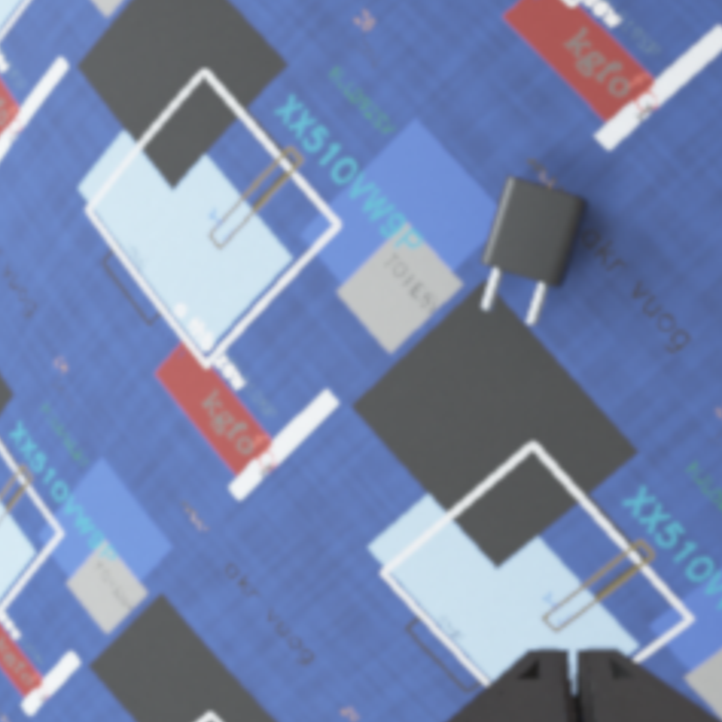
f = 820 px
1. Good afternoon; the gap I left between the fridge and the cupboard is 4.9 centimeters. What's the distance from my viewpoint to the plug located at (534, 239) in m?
~0.3 meters
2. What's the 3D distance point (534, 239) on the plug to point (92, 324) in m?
~0.228 meters
